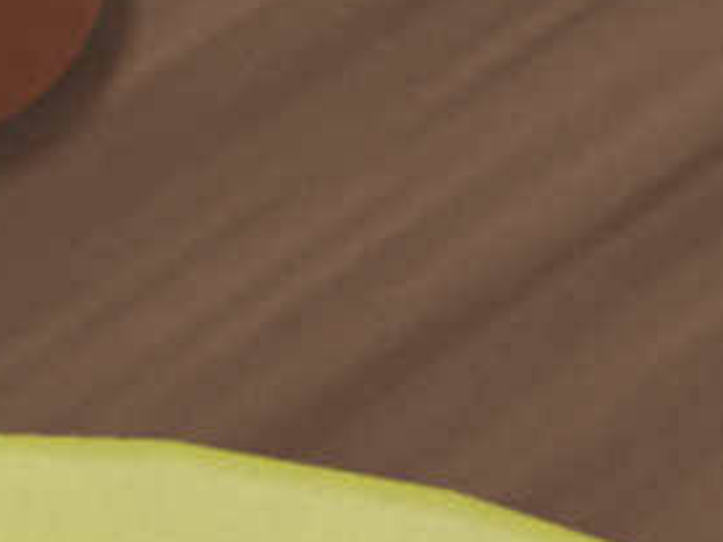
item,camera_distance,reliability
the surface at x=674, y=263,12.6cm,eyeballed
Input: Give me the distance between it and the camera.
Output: 68.3cm.
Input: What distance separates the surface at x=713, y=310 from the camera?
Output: 68cm.
